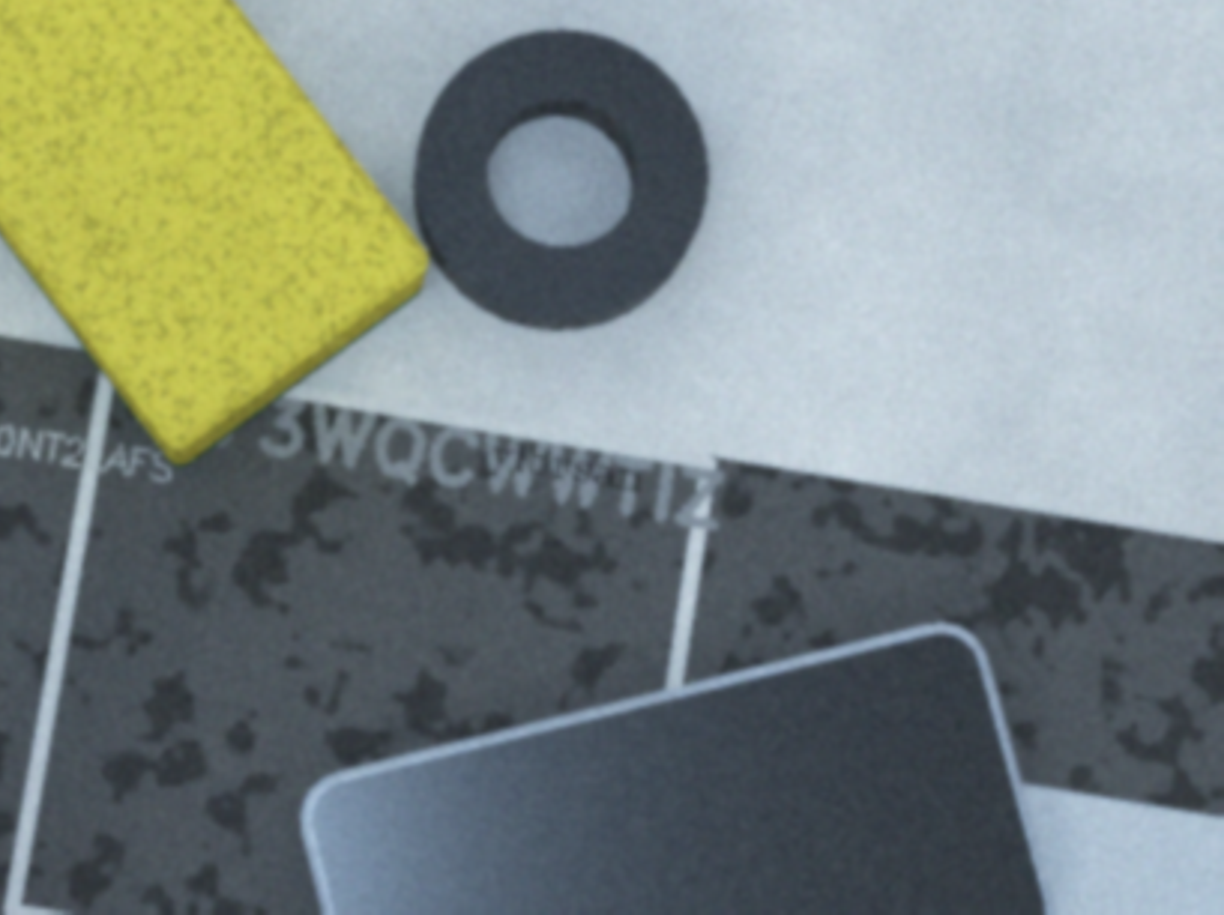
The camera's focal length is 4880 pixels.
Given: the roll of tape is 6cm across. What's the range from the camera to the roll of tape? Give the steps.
True span = 6.0 cm, as given
Edges: (414, 180), (707, 180)
Span in pixels = 707 - 414 = 293 px
Distance from the camera = focal length * true span / span in pixels = 4880 * 6.0 / 293 = 99.9 cm
